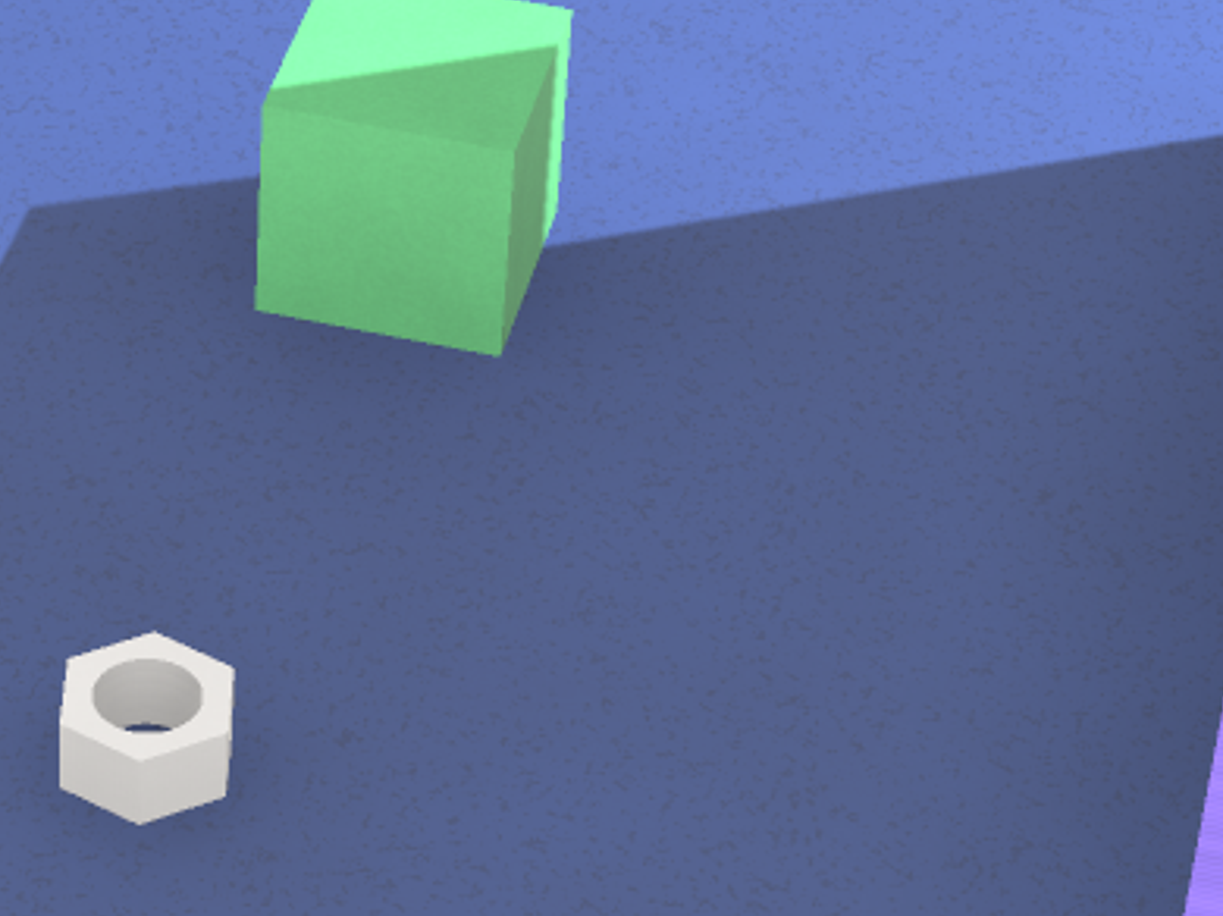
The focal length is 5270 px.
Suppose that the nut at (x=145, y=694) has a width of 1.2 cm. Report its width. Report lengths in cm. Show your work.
True span = 1.2 cm (from the question)
So the width is 1.2 cm.
